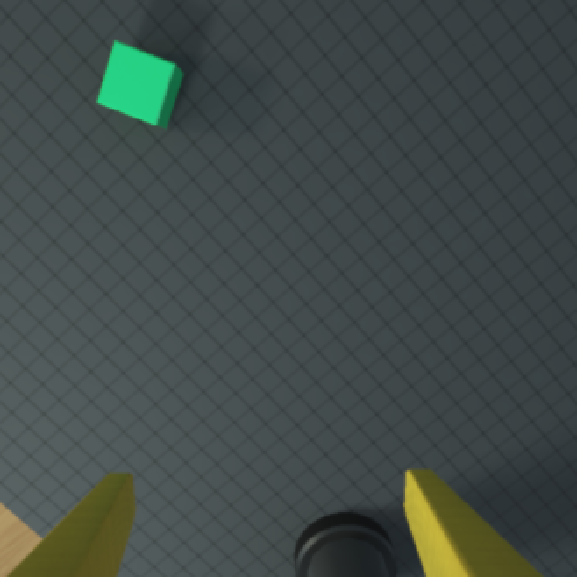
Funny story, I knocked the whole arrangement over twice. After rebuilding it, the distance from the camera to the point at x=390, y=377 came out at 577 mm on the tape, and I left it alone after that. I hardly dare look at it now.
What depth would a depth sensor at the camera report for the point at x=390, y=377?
577 mm, going by the figure you gave.
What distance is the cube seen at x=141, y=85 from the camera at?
The camera is 443 mm from the cube seen at x=141, y=85.
